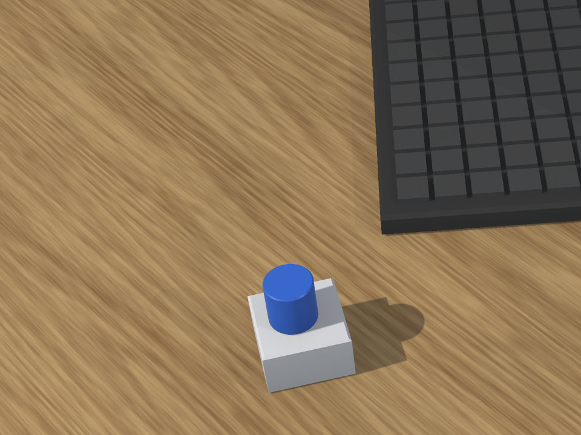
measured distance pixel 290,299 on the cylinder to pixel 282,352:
27 mm.
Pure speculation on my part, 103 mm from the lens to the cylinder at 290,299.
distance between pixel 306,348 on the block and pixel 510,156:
167 mm.
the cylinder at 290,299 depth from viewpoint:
639 mm.
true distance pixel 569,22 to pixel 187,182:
238 mm.
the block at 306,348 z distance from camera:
650 mm.
